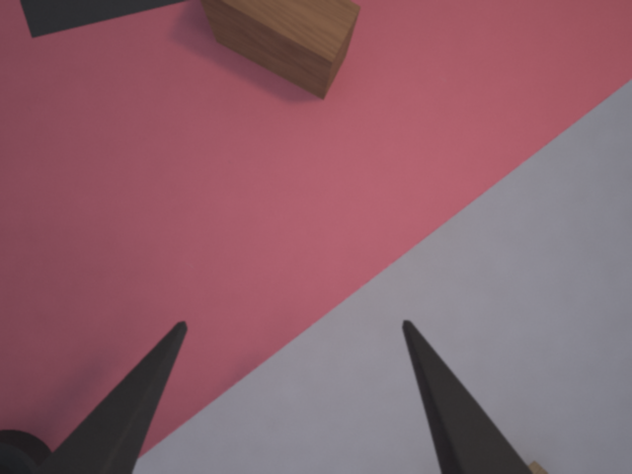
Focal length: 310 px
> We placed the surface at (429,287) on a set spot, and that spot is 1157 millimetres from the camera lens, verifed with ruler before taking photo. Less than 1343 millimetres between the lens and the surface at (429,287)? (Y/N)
Y
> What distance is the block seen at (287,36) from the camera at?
237 millimetres
